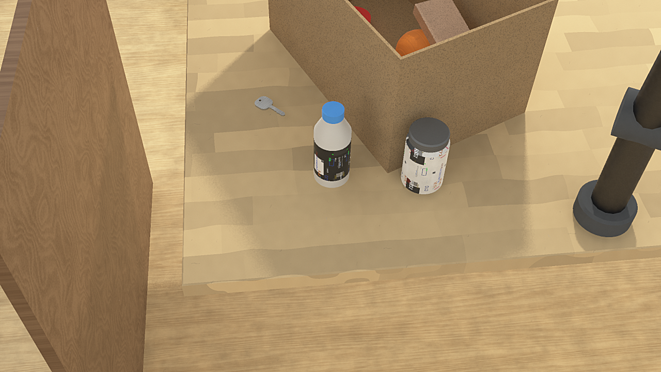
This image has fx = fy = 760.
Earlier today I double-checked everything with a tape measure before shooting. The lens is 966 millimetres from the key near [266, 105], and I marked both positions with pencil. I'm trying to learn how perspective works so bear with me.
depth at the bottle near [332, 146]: 831 millimetres
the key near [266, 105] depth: 966 millimetres
